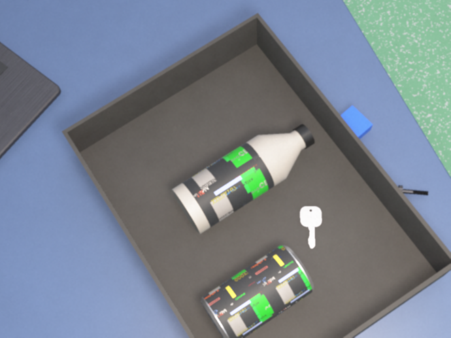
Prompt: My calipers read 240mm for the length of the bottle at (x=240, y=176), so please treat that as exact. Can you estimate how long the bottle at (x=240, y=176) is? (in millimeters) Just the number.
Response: 240

